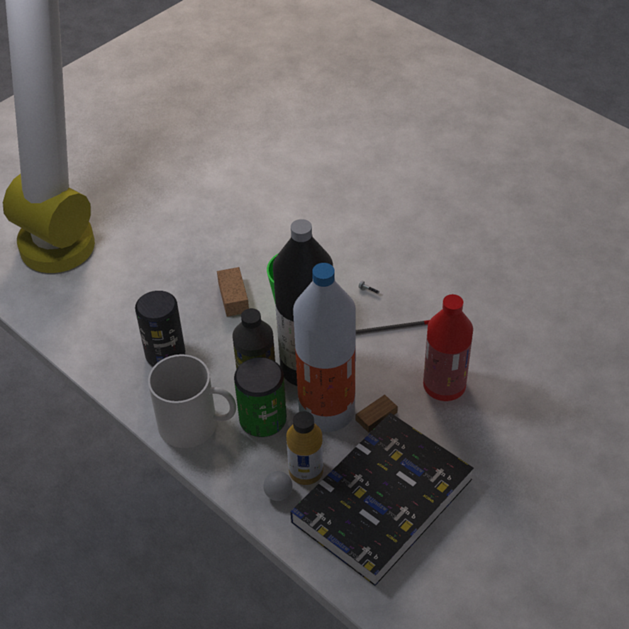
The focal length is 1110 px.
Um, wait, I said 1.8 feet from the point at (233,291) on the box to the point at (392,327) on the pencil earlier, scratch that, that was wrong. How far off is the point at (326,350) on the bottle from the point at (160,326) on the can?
approximately 1 foot

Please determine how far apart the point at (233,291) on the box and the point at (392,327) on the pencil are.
approximately 0.9 feet

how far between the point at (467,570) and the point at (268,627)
approximately 3.5 feet

